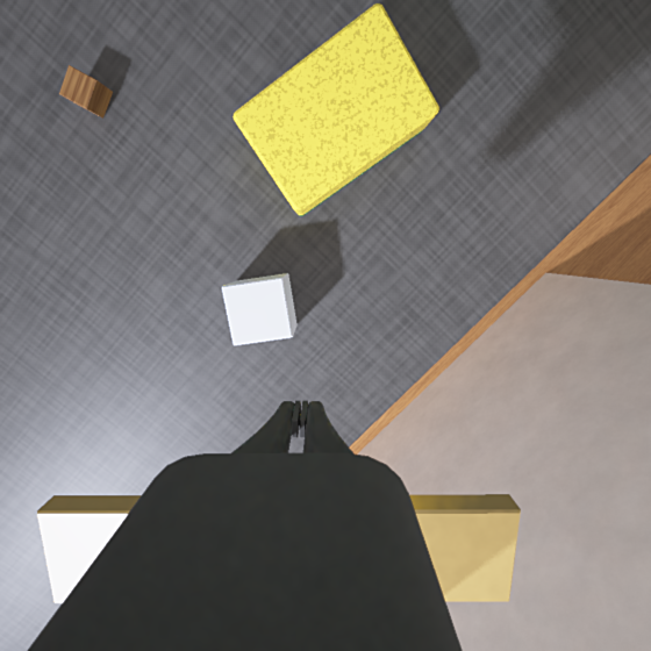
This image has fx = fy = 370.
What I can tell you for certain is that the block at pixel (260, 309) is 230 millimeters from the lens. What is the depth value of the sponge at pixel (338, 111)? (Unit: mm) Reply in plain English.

208 millimeters.

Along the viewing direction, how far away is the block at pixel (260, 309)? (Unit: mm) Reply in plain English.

It's 230 millimeters, as stated.

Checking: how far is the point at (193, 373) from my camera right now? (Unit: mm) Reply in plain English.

279 millimeters from the camera.

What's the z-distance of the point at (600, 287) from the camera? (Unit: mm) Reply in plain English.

The depth is 738 millimeters.

